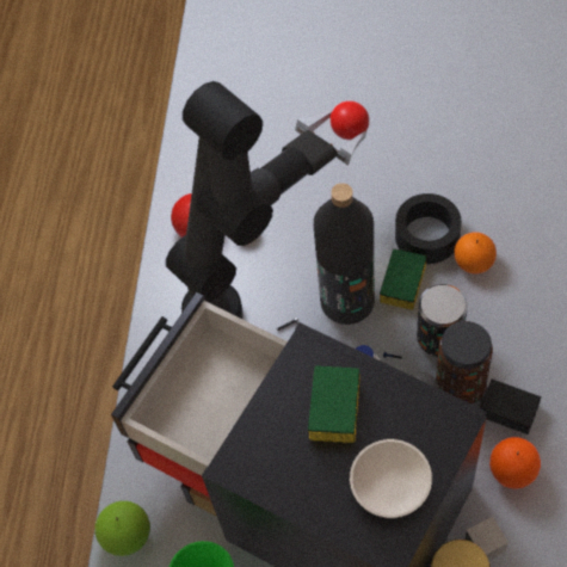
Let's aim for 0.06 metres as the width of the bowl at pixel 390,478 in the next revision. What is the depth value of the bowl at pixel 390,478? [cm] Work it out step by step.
Real size ~ 9.7 cm
Endpoints: (362, 450), (418, 506)
Size in pixels = sqrt((418 - 362)**2 + (506 - 450)**2) = 79 px
Focal length ~ 1160 px
Depth = focal length * real size / size in pixels = 1160 * 9.7 / 79 = 142.4 cm
